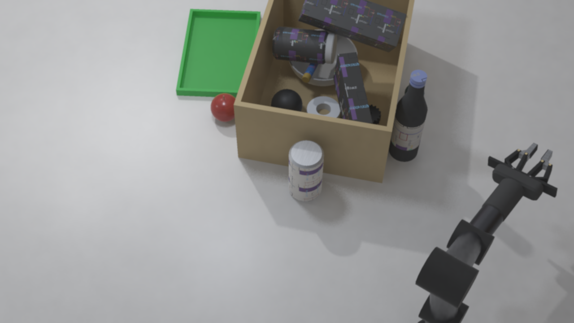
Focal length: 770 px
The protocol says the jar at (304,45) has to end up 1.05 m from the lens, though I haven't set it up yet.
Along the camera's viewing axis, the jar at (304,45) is 1.61 m out.
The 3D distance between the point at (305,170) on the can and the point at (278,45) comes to 0.32 m.
